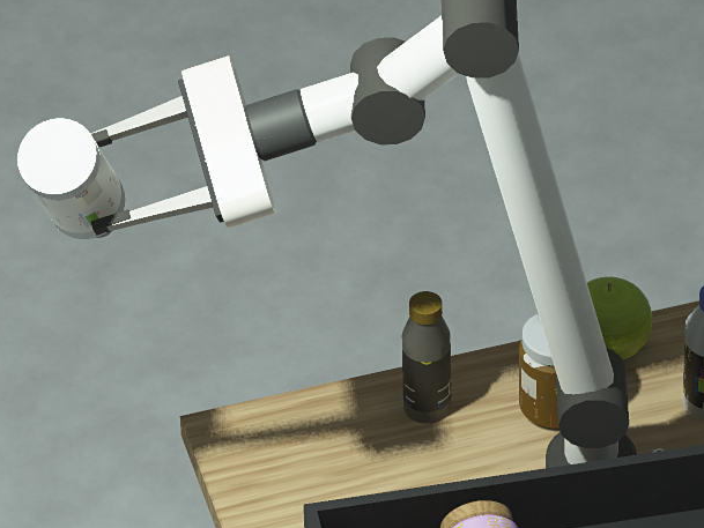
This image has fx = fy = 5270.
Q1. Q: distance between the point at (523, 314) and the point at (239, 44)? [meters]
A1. 0.57m

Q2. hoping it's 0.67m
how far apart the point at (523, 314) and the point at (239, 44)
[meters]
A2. 0.57m

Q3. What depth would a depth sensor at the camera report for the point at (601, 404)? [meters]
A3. 4.65m

